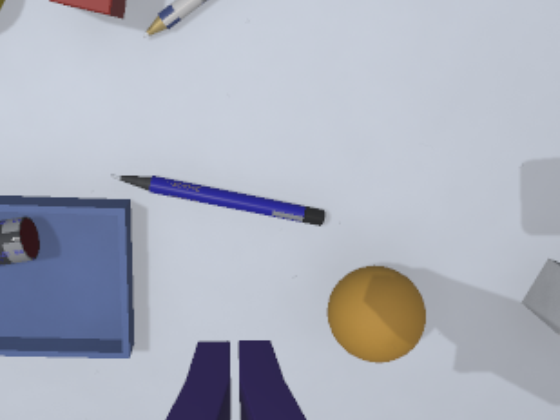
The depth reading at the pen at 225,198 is 300 mm.
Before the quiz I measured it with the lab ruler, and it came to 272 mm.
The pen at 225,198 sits 272 mm from the camera.
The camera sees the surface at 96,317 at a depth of 292 mm.
